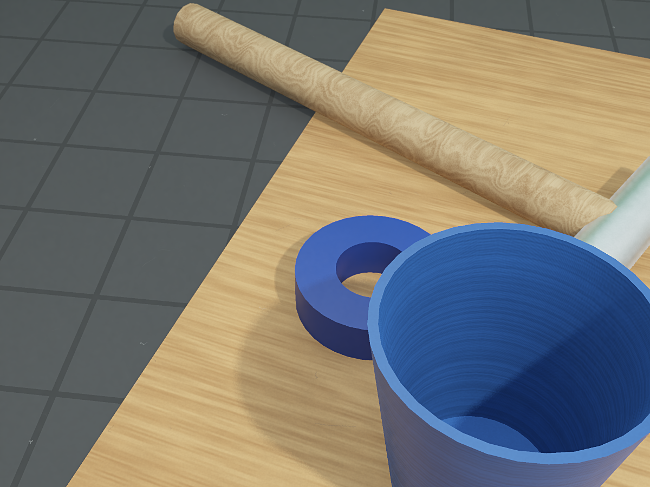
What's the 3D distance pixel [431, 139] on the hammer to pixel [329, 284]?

106 mm or so.

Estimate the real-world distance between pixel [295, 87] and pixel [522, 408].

Looks like 222 mm.

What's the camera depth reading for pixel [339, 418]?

Its depth is about 304 mm.

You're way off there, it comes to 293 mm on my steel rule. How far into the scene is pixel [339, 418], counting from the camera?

The answer is 293 mm.

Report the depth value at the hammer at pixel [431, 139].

That's 377 mm.

